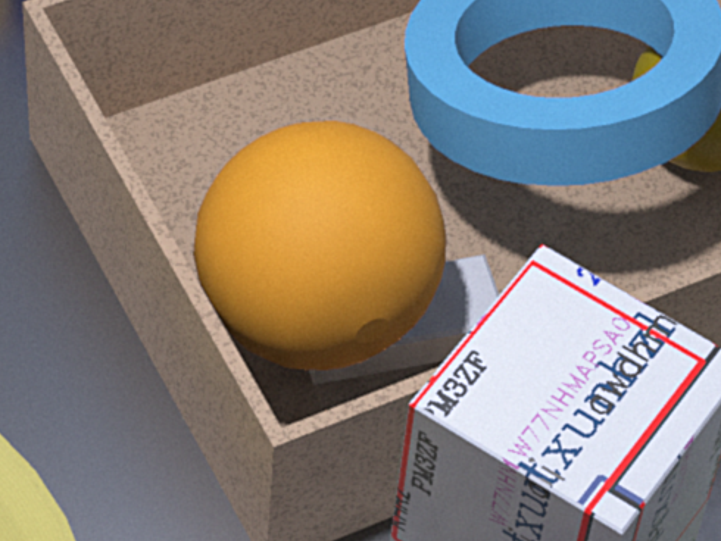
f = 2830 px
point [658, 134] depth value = 950 mm.
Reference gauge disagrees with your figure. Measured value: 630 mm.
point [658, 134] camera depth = 630 mm.
